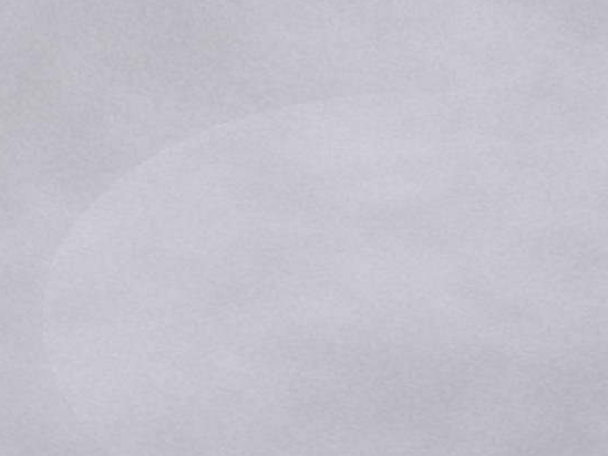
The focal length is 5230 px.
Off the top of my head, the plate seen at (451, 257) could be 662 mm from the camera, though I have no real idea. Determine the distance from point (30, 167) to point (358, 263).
50 mm
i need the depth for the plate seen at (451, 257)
747 mm
